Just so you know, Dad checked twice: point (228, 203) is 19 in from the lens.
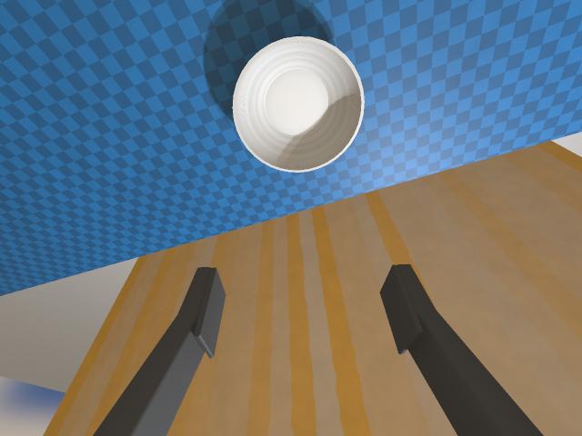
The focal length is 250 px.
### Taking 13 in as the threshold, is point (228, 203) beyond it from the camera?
Yes.

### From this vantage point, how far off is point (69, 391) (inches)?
37

